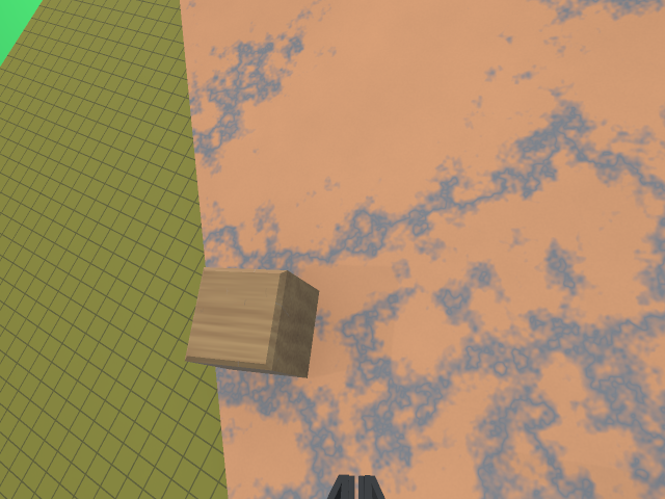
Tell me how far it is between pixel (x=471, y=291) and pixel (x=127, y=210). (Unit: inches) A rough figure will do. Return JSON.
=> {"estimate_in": 6}
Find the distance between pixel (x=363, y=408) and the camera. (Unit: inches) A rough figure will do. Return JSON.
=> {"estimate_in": 7}
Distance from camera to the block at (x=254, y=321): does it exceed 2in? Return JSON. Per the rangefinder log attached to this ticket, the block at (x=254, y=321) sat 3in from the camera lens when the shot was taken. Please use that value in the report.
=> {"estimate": true}
